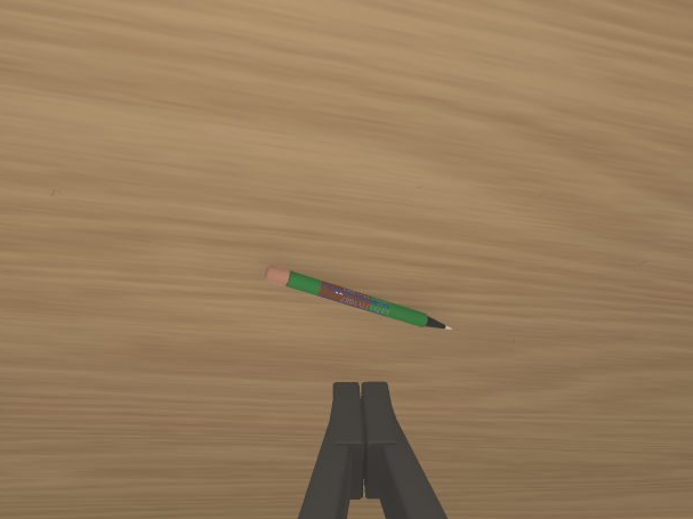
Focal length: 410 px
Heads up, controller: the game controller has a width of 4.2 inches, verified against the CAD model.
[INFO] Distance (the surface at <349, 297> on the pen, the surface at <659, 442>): 16.6 inches.
